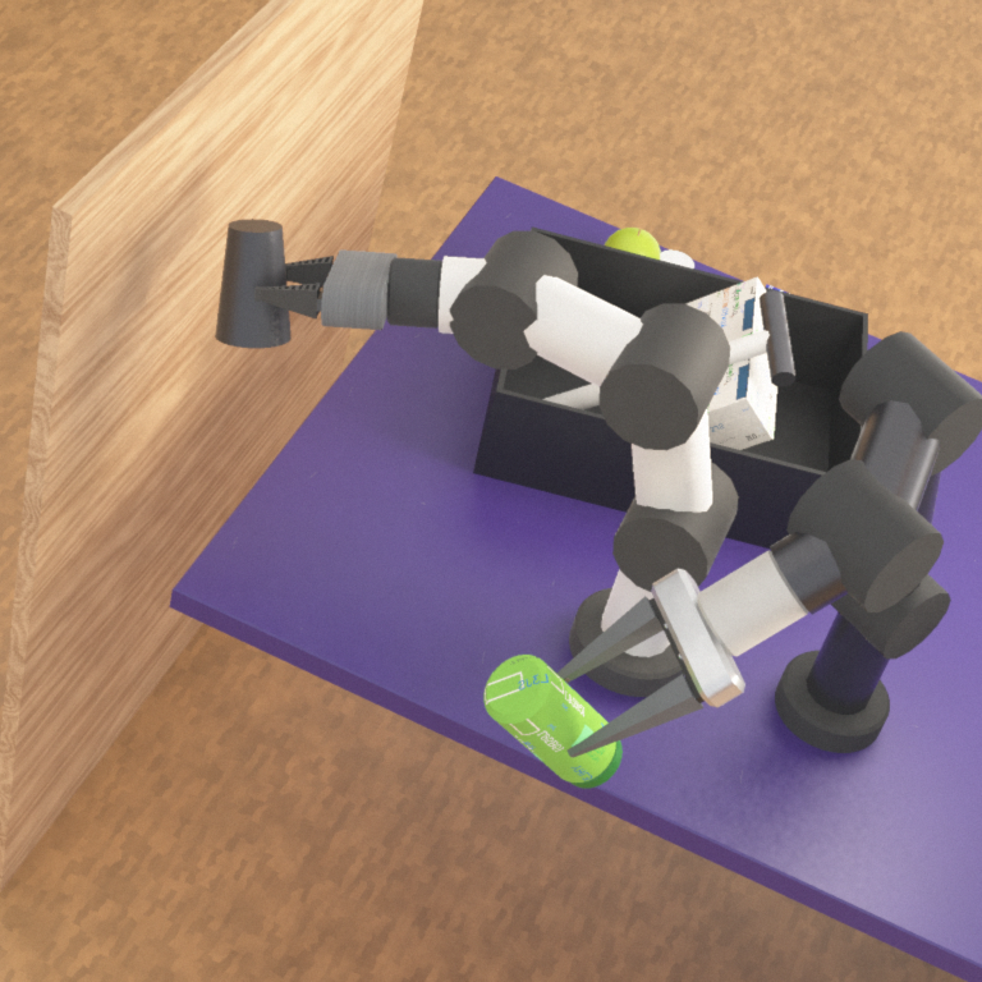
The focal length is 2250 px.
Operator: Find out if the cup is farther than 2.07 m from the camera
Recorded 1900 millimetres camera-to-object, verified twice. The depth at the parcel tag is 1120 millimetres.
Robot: No.
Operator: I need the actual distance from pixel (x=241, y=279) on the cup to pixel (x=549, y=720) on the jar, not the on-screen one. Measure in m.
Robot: 0.51 m.
